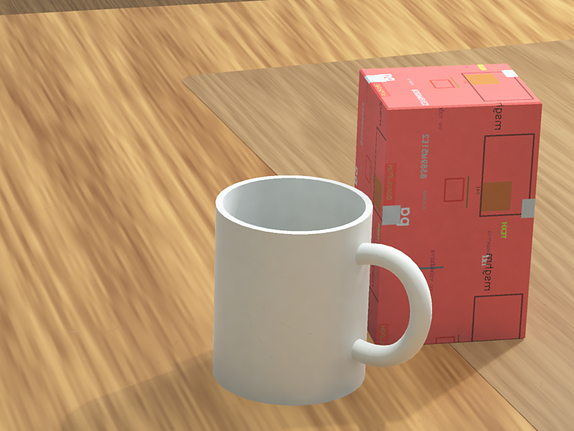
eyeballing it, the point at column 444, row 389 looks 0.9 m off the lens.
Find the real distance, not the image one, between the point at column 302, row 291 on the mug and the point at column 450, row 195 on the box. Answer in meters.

0.101 m

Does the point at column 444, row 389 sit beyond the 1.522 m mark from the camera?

no

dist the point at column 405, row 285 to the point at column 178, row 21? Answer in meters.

0.594 m

